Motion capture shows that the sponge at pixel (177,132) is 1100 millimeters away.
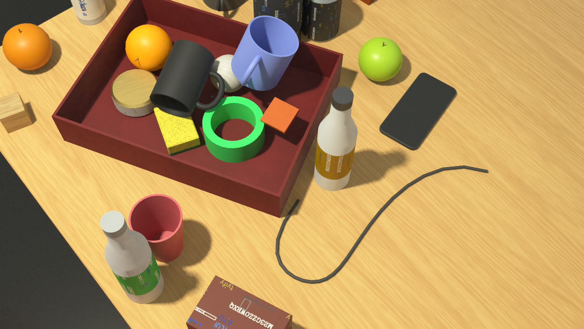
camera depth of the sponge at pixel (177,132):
1100 millimeters
